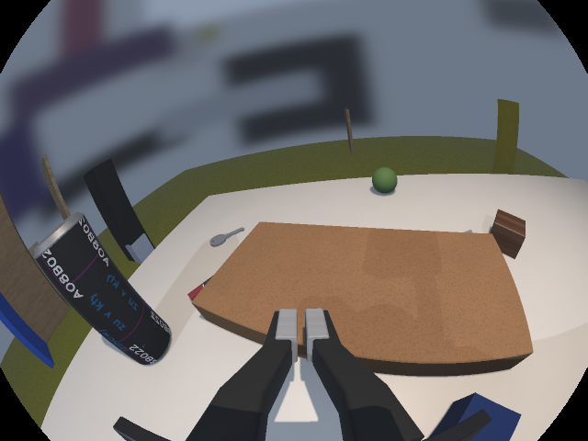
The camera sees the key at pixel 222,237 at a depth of 0.27 m.
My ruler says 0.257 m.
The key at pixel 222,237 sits 0.257 m from the camera.
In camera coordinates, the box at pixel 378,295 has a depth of 0.114 m.
